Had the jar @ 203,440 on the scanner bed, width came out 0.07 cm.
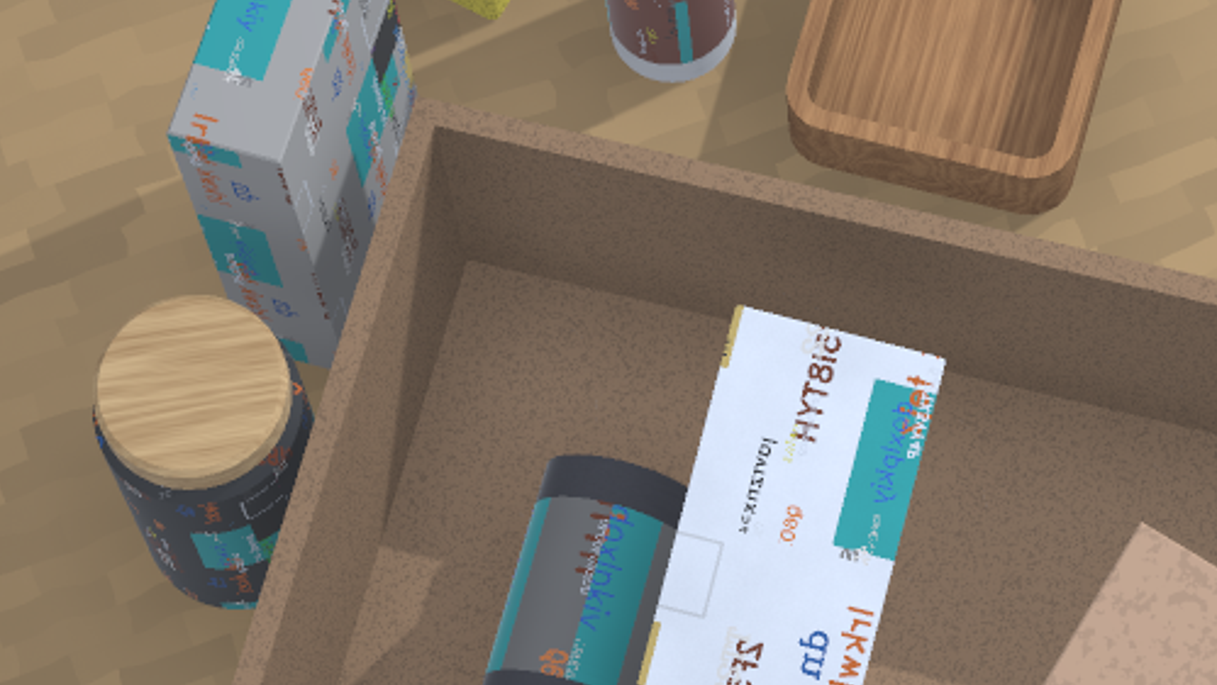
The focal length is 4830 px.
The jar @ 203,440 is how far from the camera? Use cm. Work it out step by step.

0.07 cm can't be right, so I'll go by the picture.
Actual size ≈ 6.7 cm
Endpoints: (94, 413), (296, 477)
Size in pixels = √((296 − 94)² + (477 − 413)²) = 212 px
Depth = focal length × actual size ÷ size in pixels = 4830 × 6.7 ÷ 212 = 152.6 cm
